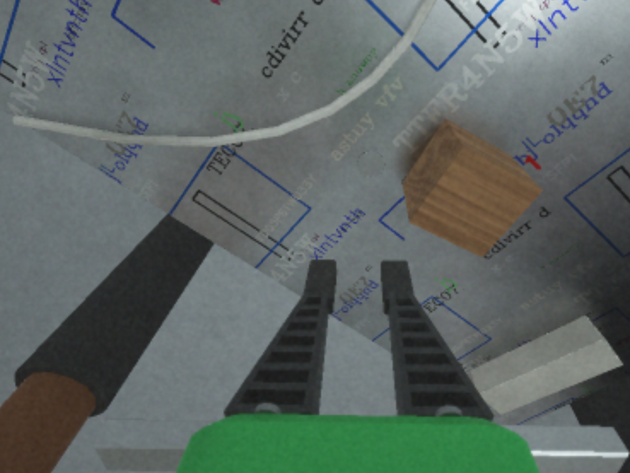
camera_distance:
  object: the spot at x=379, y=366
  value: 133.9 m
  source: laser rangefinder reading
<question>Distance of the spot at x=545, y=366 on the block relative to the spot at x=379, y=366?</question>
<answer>approx 112.2 cm</answer>
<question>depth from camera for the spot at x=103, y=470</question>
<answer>Around 205.4 cm.</answer>
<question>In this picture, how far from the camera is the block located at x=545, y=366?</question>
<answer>The depth is 28.2 cm.</answer>
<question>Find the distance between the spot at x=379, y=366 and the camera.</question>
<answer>I think there's been a mix-up: it looks like 133.9 cm, not 133.9 m.</answer>
